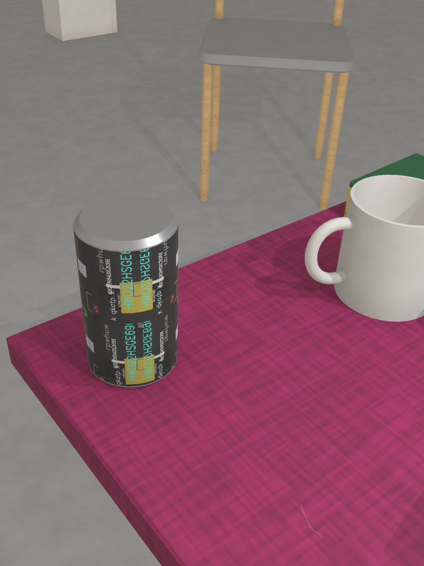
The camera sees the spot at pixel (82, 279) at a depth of 41.1 centimetres.
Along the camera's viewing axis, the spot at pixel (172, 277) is 41.6 centimetres out.
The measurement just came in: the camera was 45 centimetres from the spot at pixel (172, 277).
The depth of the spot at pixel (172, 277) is 45 centimetres.
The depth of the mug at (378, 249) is 53.1 centimetres.
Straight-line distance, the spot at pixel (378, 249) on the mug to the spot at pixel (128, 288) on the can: 22.1 centimetres.
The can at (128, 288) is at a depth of 43 centimetres.
